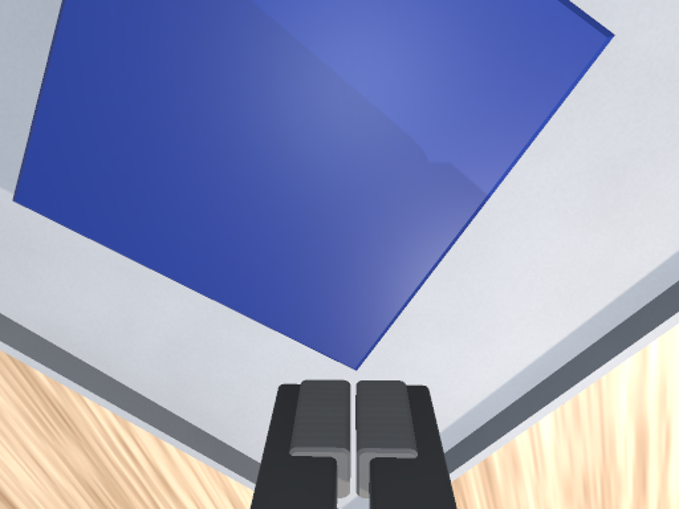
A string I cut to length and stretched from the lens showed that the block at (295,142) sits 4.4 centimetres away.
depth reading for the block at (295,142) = 4.4 centimetres.
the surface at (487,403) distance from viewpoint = 11.9 centimetres.
